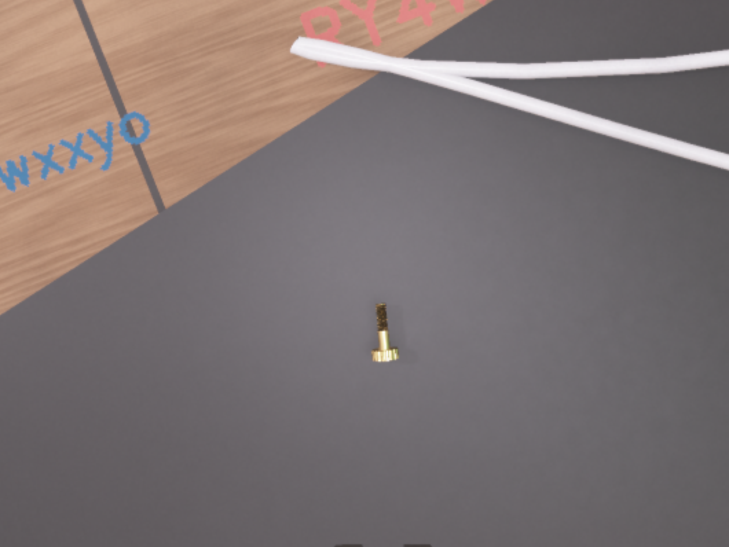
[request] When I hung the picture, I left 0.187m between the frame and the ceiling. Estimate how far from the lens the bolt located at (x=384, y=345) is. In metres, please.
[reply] 0.296m.
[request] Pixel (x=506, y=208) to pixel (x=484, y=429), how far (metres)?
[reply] 0.08m.
